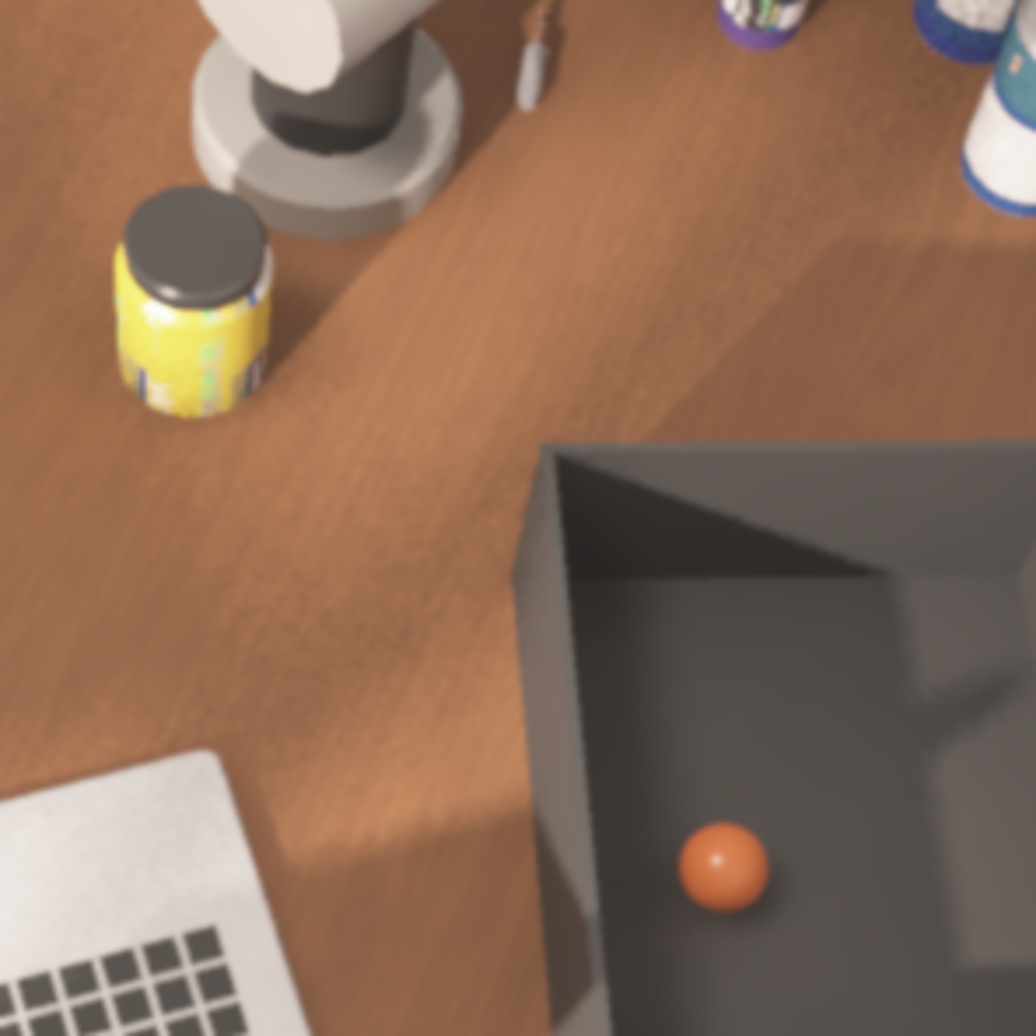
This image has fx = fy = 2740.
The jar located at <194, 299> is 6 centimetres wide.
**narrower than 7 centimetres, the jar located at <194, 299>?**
Yep.

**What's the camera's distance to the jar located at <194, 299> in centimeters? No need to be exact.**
About 110 centimetres.

